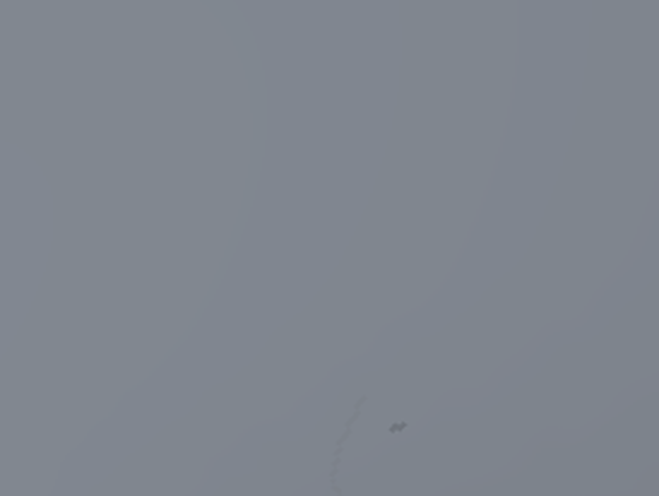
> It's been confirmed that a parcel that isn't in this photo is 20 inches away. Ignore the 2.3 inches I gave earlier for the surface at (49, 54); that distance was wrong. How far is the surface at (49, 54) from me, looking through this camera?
3 inches
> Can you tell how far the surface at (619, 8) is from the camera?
2.9 inches
